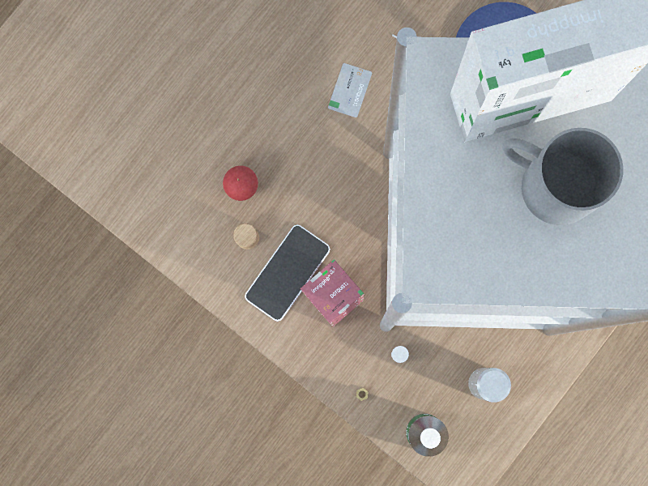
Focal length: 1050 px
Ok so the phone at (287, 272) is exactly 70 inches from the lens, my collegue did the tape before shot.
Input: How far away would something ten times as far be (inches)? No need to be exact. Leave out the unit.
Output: 700
